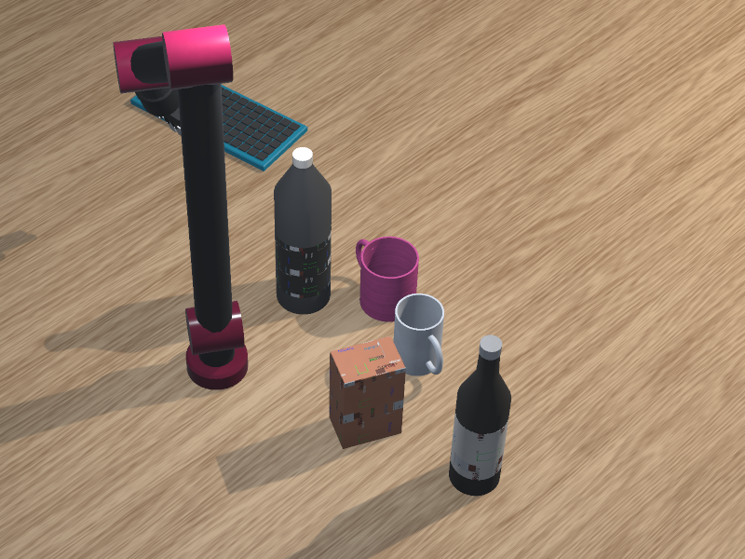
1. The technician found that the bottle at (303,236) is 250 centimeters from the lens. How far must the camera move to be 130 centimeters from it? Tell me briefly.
It works out to 120 centimeters.
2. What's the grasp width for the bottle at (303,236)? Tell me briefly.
9 centimeters wide.
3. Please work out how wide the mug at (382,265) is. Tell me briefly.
9 centimeters wide.
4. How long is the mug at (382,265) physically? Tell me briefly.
It's 14 centimeters long.
